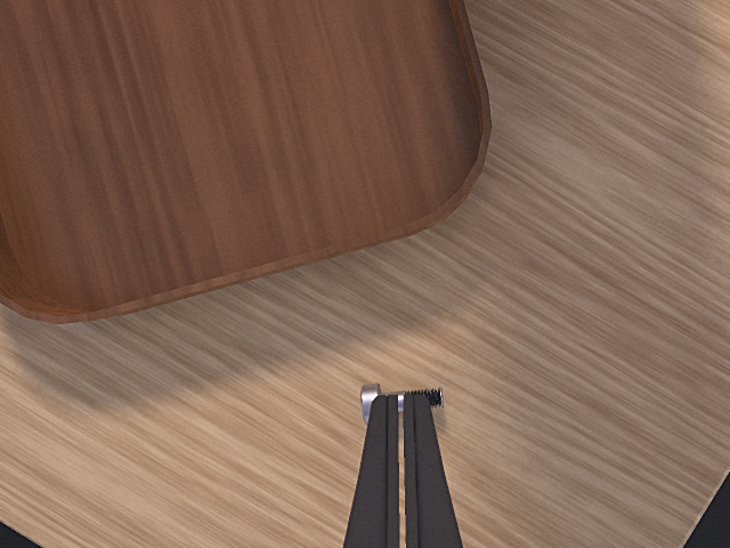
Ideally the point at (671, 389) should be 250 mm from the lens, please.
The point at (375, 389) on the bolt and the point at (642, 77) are 113 mm apart.
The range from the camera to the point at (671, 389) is 200 mm.
